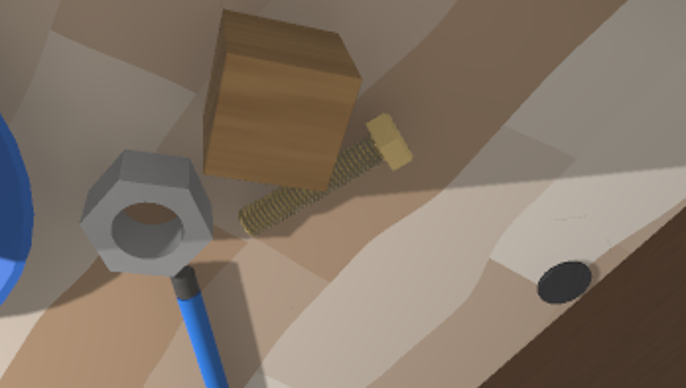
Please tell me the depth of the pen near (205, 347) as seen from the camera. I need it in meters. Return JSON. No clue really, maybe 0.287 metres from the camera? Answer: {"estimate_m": 0.257}
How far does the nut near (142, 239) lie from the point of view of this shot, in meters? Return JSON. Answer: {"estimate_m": 0.221}
